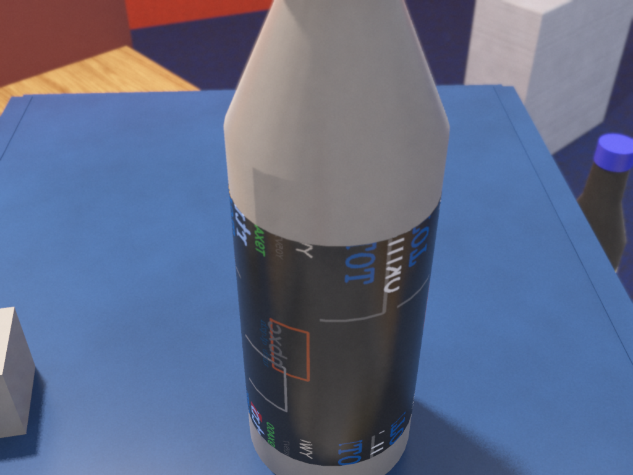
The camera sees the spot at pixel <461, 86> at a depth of 46.1 centimetres.
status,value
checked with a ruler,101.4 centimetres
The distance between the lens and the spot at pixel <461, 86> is 101.4 centimetres.
